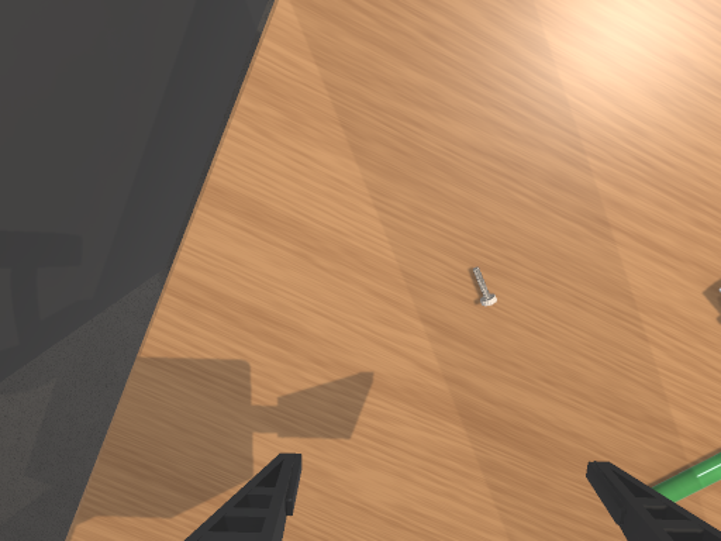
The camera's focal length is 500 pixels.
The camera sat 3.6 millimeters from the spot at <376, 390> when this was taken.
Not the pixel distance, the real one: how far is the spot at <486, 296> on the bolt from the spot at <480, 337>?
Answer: My estimate is 23 millimeters.
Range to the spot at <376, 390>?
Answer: I think there's been a mix-up: it looks like 246 millimeters, not 3.6 millimeters.
